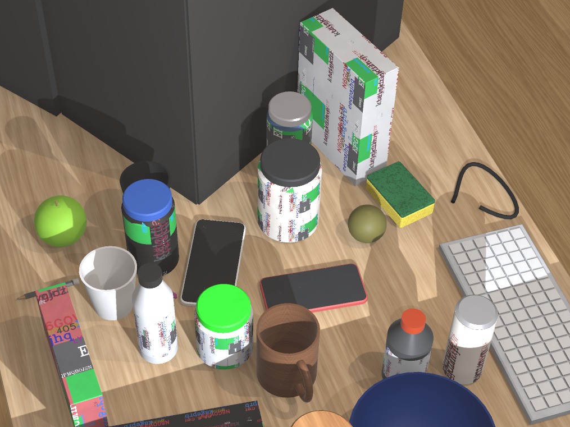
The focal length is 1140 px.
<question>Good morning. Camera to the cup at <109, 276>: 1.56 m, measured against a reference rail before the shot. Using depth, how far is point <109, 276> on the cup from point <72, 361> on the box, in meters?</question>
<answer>Around 0.19 m.</answer>
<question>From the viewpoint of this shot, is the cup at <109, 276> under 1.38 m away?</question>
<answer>No.</answer>
